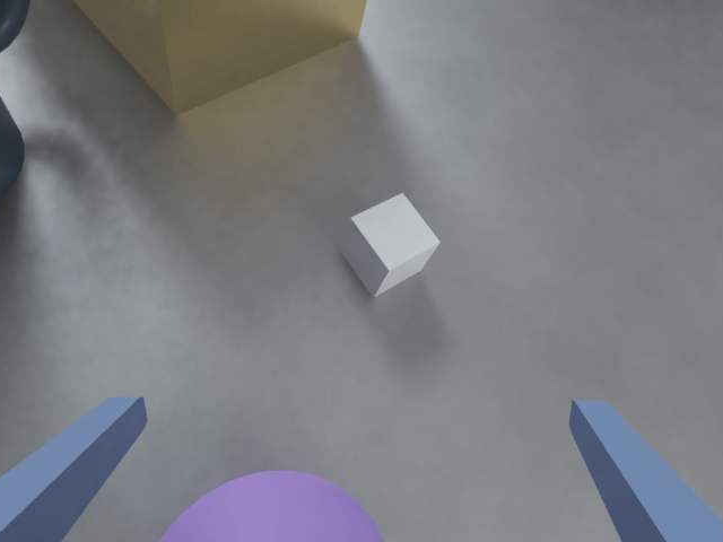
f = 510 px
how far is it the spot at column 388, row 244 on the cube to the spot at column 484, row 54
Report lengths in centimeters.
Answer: Somewhere around 17 cm.
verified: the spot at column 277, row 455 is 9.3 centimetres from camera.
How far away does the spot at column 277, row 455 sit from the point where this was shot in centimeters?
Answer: Using the given value, 9.3 cm.
